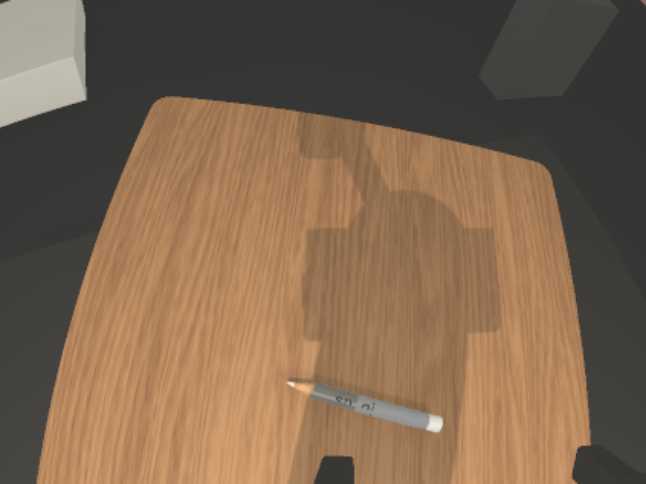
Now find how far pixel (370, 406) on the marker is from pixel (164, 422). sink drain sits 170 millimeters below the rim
144 millimeters
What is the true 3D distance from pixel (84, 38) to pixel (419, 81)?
1556 millimeters
